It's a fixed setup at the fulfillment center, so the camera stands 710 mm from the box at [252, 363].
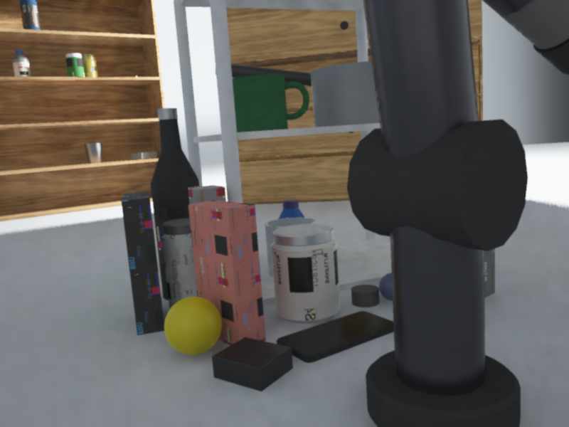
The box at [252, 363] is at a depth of 710 mm.
